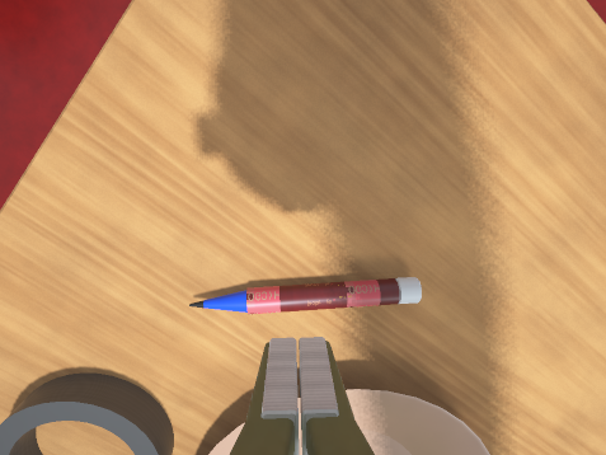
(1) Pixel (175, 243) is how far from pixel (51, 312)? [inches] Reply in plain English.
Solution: It's about 3.4 inches.
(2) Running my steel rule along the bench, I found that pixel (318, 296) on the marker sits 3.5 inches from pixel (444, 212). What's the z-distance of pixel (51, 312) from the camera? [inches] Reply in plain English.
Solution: The depth is 7.6 inches.
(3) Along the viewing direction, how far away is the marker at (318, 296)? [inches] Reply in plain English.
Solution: The camera is 7.4 inches from the marker at (318, 296).
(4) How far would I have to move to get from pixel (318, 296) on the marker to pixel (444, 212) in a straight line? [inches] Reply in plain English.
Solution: The stated value is 3.5 inches.
